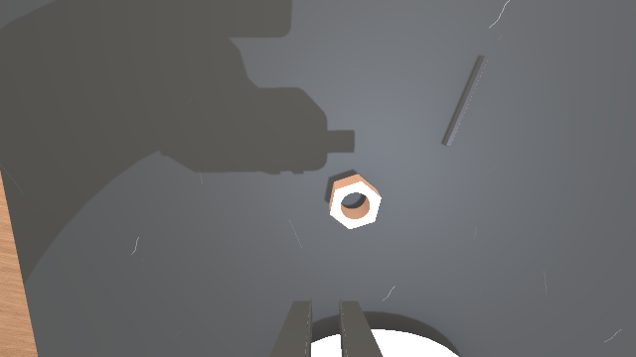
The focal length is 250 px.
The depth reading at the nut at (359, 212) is 18.4 cm.
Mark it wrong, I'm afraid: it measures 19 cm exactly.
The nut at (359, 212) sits 19 cm from the camera.
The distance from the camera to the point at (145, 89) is 17.1 cm.
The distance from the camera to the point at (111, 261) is 21.7 cm.
